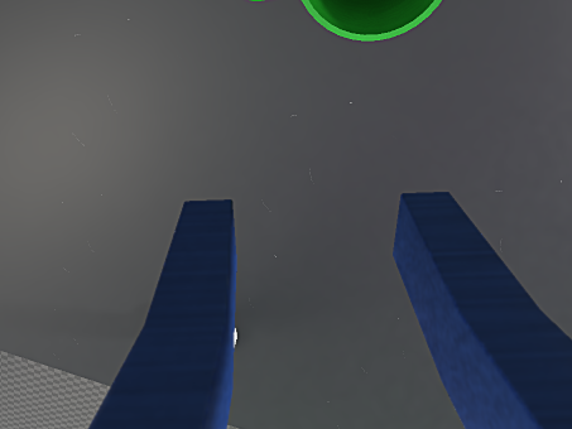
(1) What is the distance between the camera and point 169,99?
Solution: 386 millimeters.
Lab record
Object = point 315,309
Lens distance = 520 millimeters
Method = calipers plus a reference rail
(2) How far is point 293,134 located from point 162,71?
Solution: 111 millimeters.
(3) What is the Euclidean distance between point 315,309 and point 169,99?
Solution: 258 millimeters.
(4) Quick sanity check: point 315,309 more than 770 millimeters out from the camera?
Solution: No.
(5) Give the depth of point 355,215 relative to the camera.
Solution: 438 millimeters.
